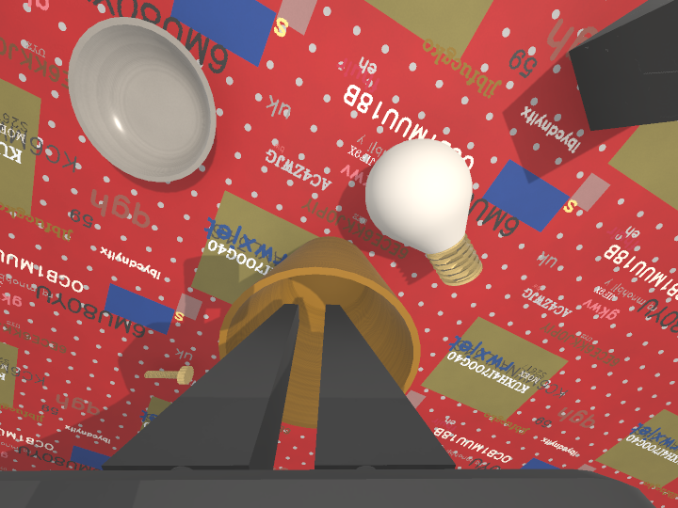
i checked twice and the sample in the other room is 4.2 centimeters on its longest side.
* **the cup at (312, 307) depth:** 19.5 centimeters
